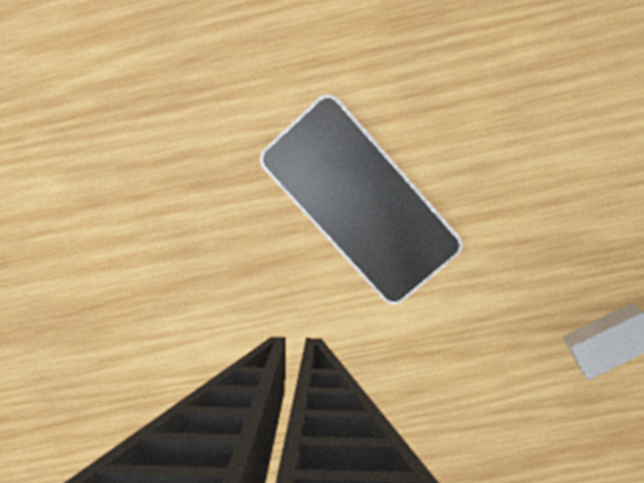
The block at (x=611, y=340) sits 43 centimetres from the camera.
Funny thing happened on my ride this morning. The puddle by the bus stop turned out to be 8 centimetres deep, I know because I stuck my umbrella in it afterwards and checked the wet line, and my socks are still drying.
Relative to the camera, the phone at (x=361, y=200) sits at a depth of 44 centimetres.
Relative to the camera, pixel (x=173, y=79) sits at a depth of 45 centimetres.
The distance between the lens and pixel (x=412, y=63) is 43 centimetres.
